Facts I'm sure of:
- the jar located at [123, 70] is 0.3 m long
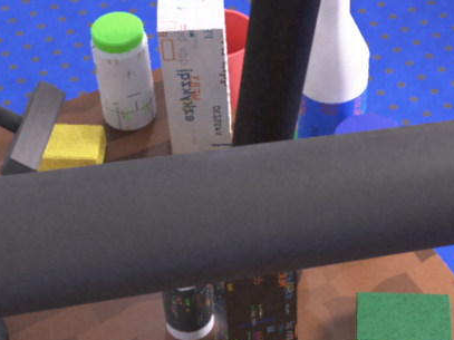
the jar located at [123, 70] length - 0.3 m
